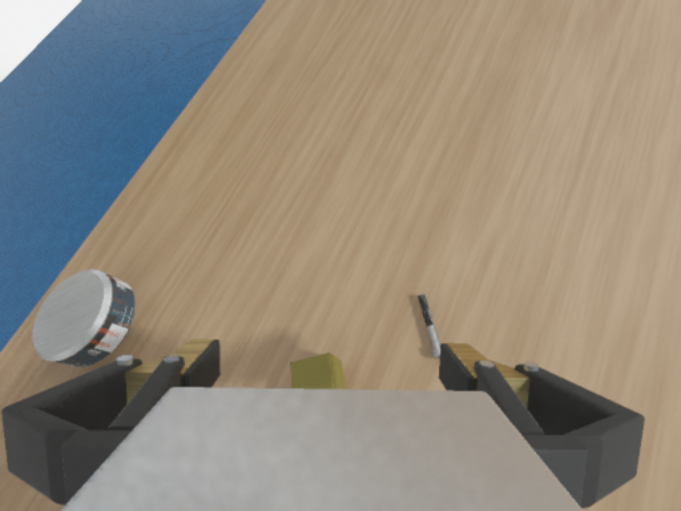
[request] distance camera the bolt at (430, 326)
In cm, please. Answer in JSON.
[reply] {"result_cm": 24.3}
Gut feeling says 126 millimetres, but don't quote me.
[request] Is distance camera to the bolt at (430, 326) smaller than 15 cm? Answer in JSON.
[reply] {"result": false}
